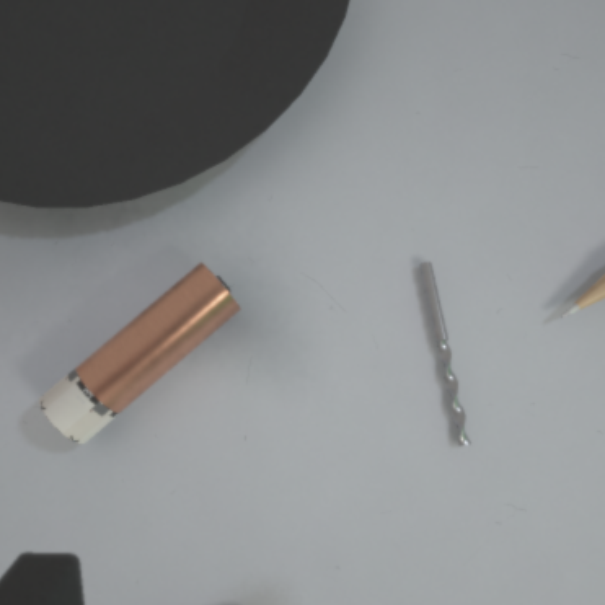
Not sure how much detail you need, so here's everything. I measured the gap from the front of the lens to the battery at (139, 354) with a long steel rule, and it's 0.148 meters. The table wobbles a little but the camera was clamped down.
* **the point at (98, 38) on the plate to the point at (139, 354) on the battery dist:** 0.123 meters
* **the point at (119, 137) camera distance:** 0.183 meters
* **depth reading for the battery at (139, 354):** 0.148 meters
